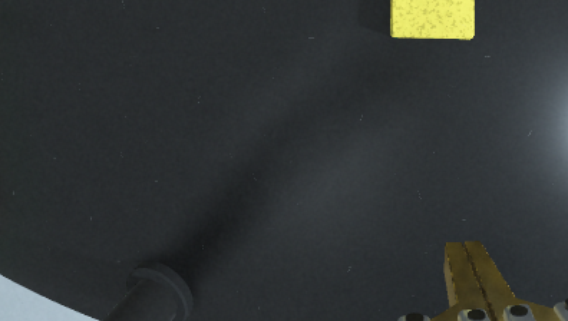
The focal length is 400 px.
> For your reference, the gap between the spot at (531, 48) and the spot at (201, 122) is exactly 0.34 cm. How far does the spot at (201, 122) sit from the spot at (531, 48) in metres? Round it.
Roughly 0.34 meters. The 0.34 cm figure must have the wrong number or unit.
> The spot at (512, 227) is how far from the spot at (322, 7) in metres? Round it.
0.3 meters
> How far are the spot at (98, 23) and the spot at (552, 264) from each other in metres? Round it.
0.58 meters
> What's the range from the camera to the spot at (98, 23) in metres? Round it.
0.42 meters
